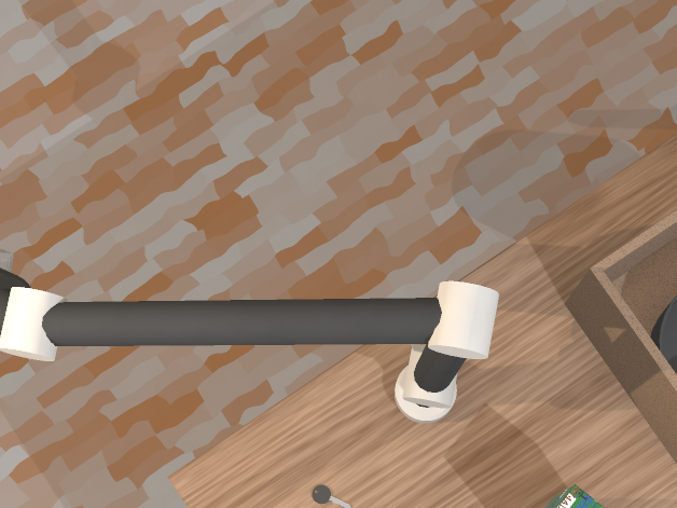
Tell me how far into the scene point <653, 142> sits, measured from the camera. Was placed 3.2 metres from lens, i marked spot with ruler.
3.2 metres
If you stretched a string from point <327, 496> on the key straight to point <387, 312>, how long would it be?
0.55 metres
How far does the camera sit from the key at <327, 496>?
2.2 metres
